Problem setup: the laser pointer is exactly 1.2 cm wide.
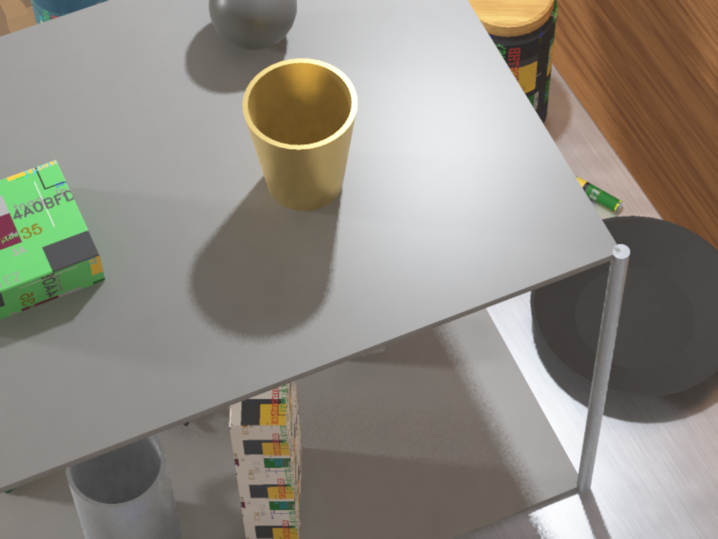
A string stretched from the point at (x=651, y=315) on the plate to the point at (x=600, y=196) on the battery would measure 11 cm.
